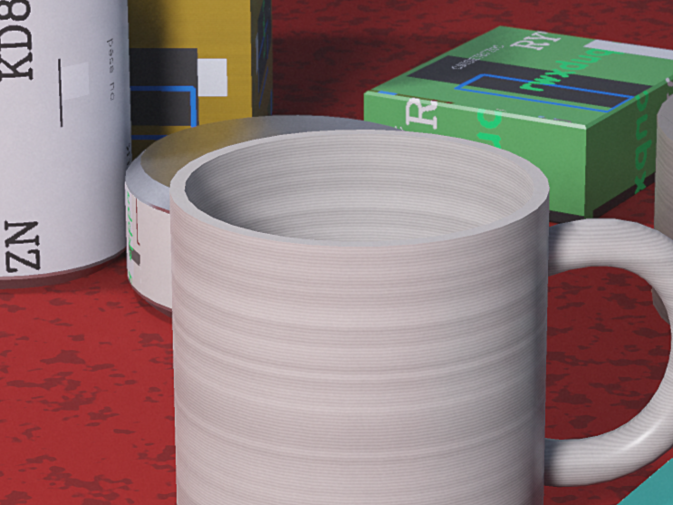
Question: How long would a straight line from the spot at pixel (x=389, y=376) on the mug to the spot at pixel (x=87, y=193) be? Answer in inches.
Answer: 9 inches.

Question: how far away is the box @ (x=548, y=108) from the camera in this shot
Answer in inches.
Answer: 35 inches.

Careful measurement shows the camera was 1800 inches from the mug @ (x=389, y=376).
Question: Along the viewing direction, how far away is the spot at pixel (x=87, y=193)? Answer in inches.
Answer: 32 inches.

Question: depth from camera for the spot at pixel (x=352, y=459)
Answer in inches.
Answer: 24 inches.

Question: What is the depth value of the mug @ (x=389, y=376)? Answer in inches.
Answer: I think there's been a mix-up: it looks like 24 inches, not 1800 inches.

